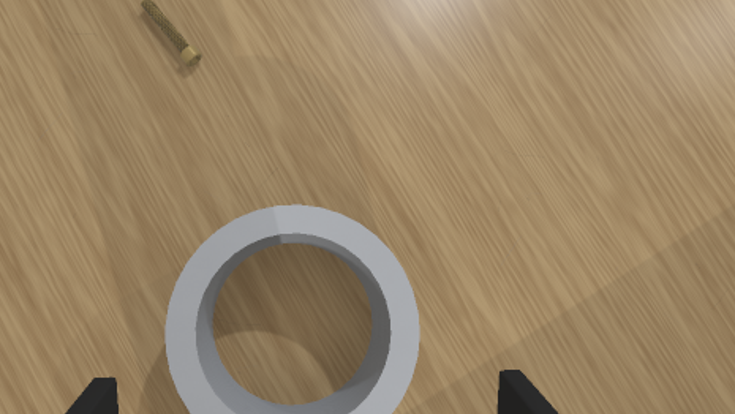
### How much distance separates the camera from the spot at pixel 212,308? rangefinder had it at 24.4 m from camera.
I think there's been a mix-up: it looks like 24.4 centimeters, not 24.4 m.

